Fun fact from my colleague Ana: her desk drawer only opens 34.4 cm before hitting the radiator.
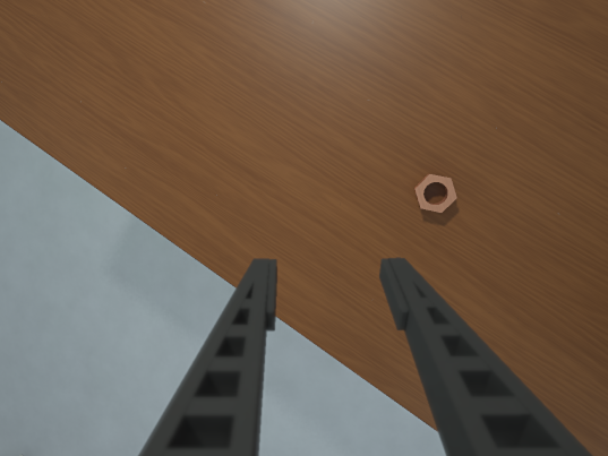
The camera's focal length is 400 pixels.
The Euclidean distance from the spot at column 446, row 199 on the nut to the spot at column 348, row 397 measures 116.8 cm.
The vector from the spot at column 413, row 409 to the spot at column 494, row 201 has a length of 17.8 cm.
